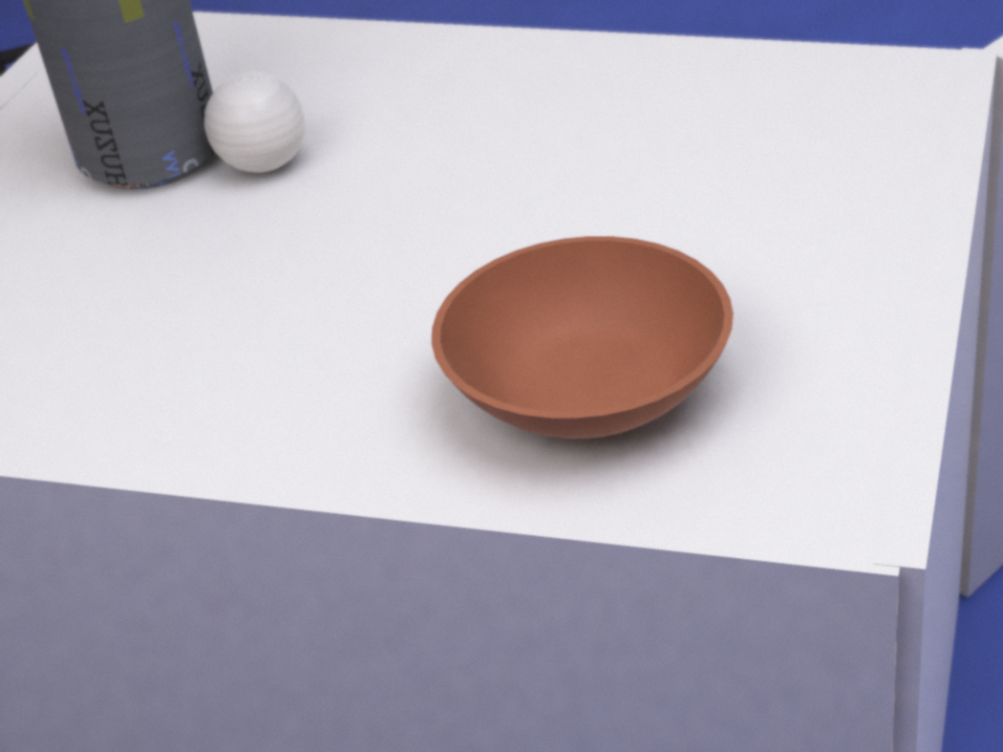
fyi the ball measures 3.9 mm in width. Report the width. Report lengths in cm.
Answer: It looks closer to 3.9 centimetres, so I'd double-check that 3.9 mm.
